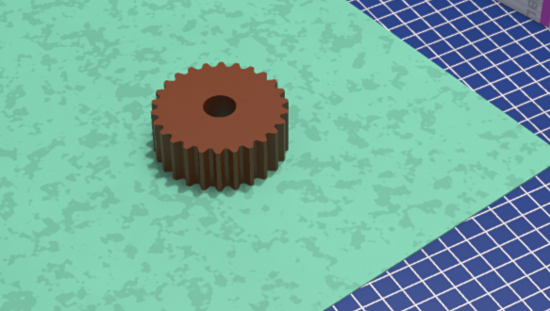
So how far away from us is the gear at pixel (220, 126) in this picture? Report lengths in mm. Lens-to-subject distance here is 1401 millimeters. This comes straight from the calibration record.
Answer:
1401 millimeters
